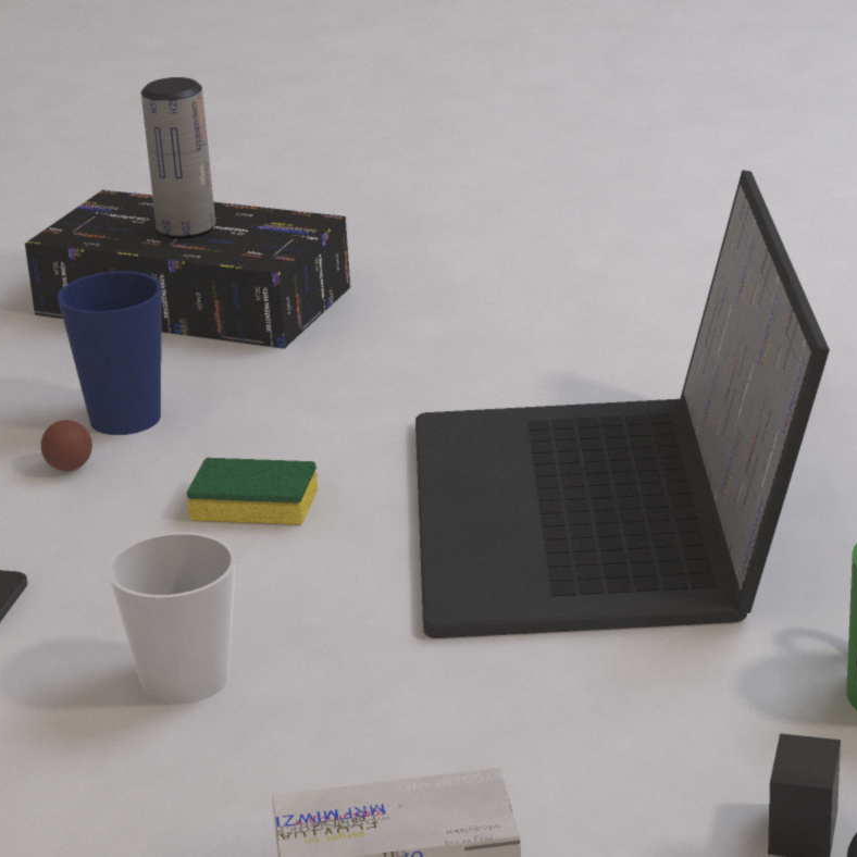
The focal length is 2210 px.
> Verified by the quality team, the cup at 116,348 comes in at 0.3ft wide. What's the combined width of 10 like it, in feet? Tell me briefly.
That would be 3ft.
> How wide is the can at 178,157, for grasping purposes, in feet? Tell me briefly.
0.2ft wide.
